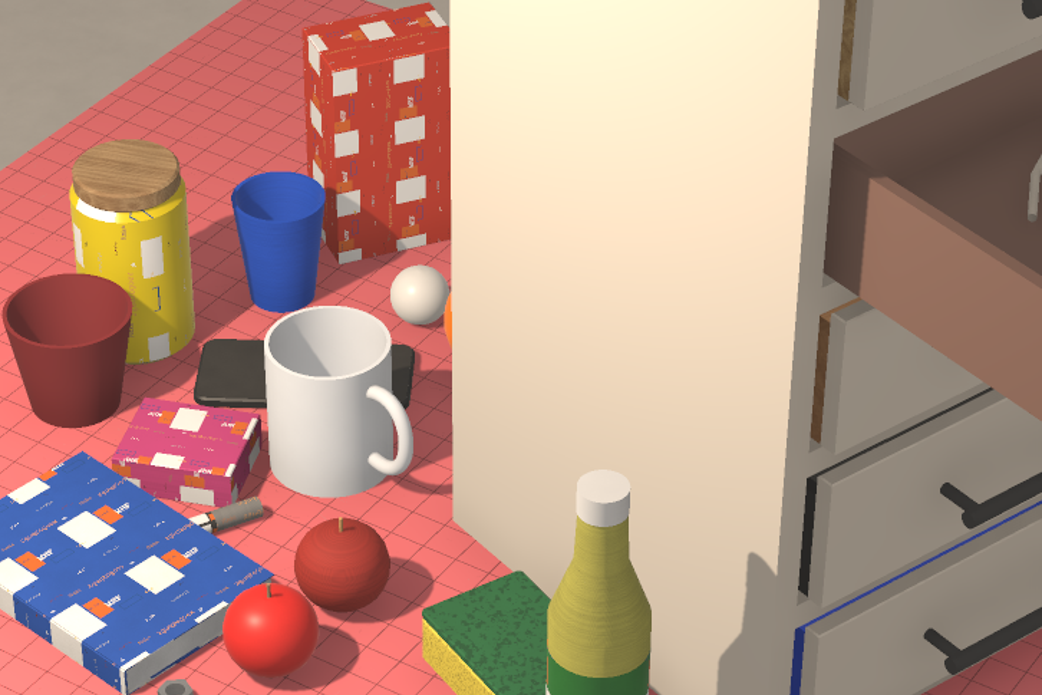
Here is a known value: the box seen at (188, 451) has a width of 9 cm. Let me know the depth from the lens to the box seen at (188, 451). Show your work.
Physical size ~ 9.0 cm (as stated)
Opposite edges: (120, 443), (252, 462)
Size in pixels = sqrt((252 - 120)**2 + (462 - 443)**2) = 133 px
Focal length ~ 3200 px
Distance from the camera = focal length * physical size / size in pixels = 3200 * 9.0 / 133 = 216.5 cm
